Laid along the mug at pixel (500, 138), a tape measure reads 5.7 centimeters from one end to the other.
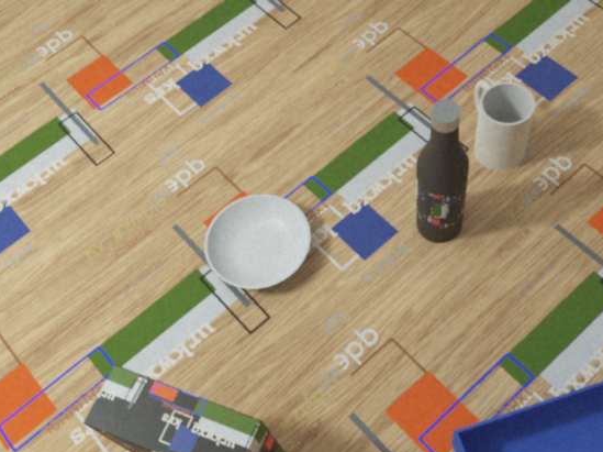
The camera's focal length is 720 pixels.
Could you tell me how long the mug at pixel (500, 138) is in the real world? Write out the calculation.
True size ≈ 5.7 cm (from the question)
No estimate is needed, so the answer is 5.7 cm.
